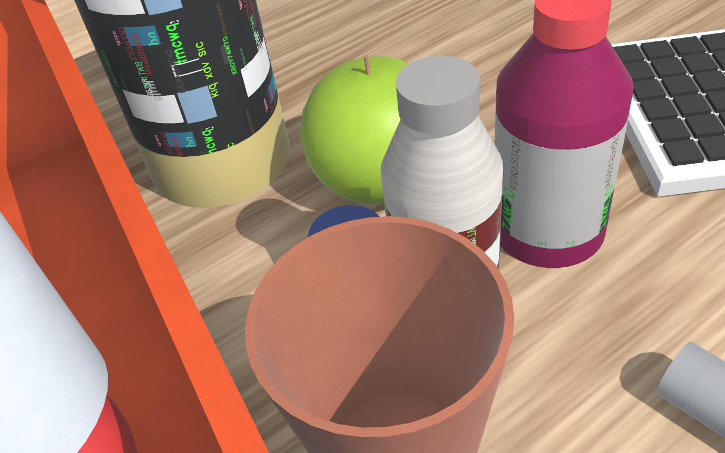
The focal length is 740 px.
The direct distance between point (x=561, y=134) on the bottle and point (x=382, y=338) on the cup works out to 4.5 inches.
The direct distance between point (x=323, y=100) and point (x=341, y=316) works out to 5.2 inches.
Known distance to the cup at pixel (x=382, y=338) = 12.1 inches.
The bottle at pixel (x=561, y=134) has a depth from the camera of 12.3 inches.
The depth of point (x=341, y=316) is 11.5 inches.
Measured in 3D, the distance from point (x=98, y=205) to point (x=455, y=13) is 11.4 inches.
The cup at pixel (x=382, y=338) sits 12.1 inches from the camera.
